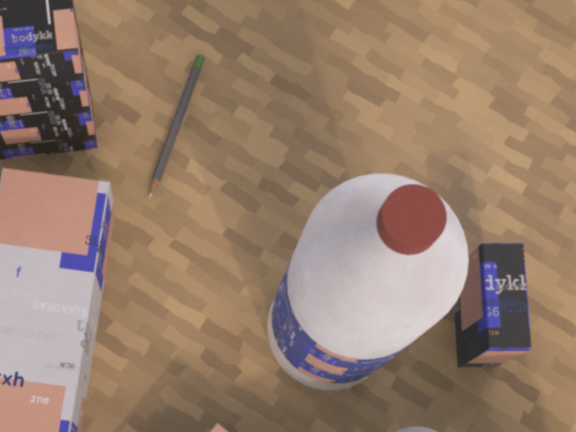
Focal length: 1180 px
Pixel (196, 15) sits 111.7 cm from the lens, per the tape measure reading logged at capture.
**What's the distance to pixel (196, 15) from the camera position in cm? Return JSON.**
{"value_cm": 111.7}

